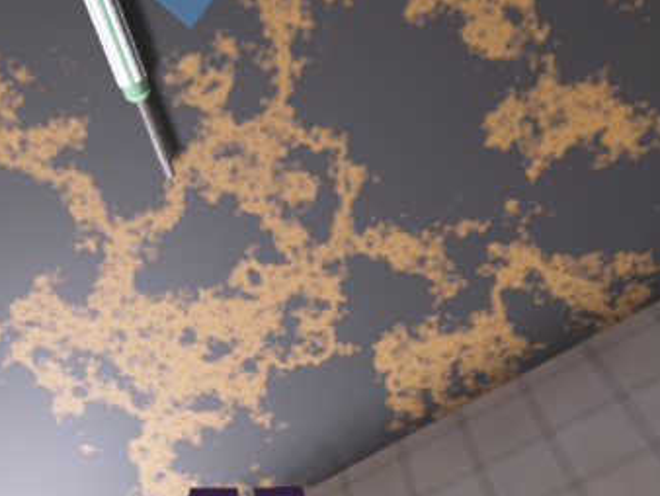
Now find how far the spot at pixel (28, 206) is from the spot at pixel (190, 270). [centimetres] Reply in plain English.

The segment joining the spot at pixel (190, 270) and the spot at pixel (28, 206) has a length of 10 centimetres.

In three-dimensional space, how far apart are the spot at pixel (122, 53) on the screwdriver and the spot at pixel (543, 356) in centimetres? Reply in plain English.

The direct distance between the spot at pixel (122, 53) on the screwdriver and the spot at pixel (543, 356) works out to 31 centimetres.

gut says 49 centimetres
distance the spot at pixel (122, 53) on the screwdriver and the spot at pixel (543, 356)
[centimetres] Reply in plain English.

Straight-line distance, the spot at pixel (122, 53) on the screwdriver to the spot at pixel (543, 356): 31 centimetres.

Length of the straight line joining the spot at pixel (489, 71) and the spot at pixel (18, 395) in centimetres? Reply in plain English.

The direct distance between the spot at pixel (489, 71) and the spot at pixel (18, 395) works out to 35 centimetres.

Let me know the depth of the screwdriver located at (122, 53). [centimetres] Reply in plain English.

In camera coordinates, the screwdriver located at (122, 53) has a depth of 41 centimetres.

